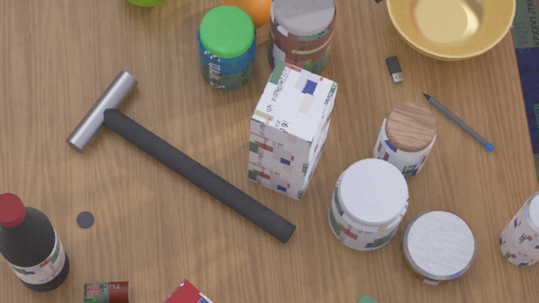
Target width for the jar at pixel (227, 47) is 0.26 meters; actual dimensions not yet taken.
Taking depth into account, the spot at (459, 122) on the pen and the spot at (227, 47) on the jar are 0.31 meters apart.
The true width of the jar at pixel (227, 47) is 0.07 meters.
